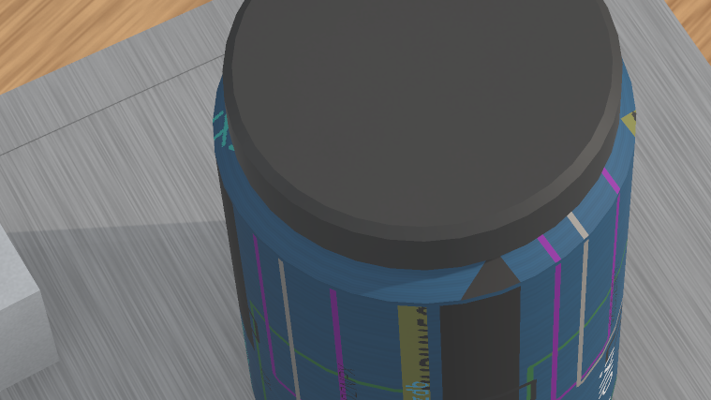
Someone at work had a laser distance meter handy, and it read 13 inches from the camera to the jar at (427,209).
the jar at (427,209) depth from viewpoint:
13 inches
